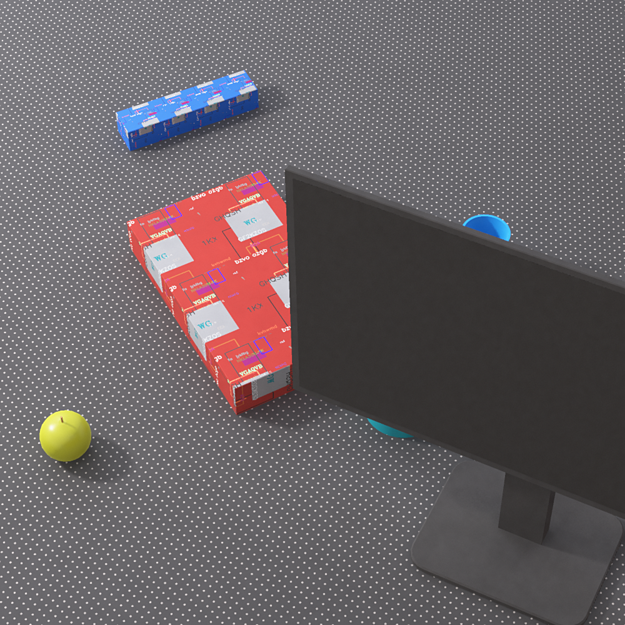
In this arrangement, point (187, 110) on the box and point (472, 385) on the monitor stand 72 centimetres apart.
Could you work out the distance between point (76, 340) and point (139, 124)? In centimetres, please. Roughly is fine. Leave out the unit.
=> 34
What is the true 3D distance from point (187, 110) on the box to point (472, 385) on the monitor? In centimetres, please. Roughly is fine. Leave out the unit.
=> 72
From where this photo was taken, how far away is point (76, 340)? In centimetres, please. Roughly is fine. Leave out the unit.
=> 189
